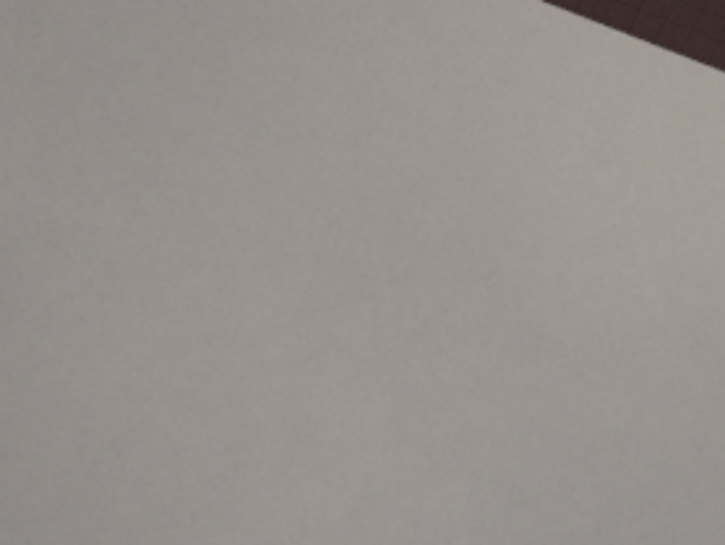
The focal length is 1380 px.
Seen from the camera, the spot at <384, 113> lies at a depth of 8 inches.
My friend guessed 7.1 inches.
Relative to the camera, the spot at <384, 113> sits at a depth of 8 inches.
